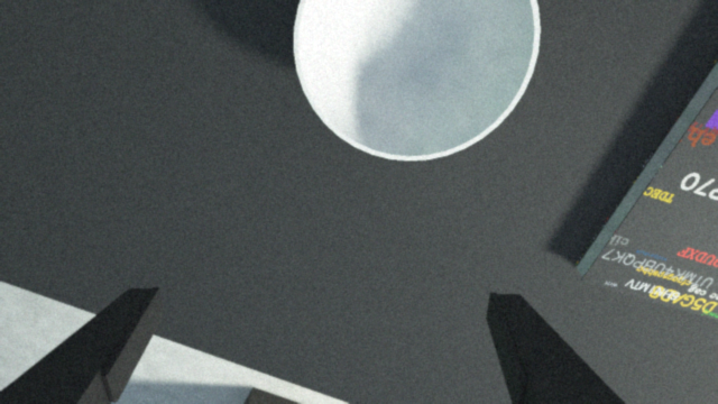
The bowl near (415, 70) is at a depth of 0.34 meters.
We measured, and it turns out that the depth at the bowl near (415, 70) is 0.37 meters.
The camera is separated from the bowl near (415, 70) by 0.37 meters.
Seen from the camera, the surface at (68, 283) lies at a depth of 0.49 meters.
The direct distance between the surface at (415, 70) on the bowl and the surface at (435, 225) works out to 0.14 meters.
